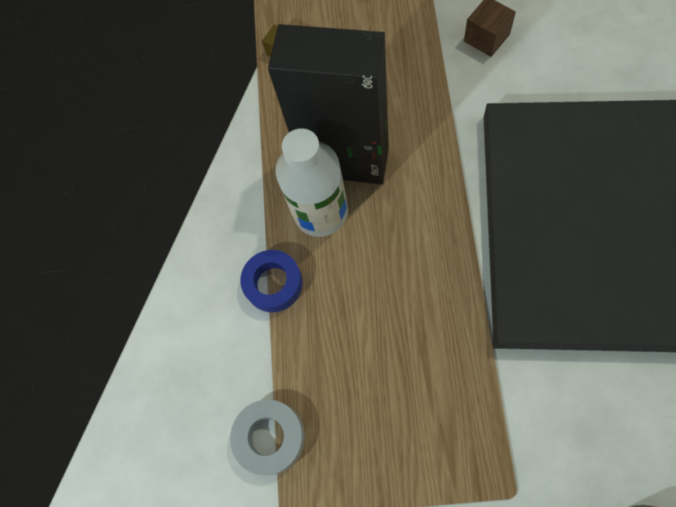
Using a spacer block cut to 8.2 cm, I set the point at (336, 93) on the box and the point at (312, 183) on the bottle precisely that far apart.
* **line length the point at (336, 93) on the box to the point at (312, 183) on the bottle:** 8.2 cm
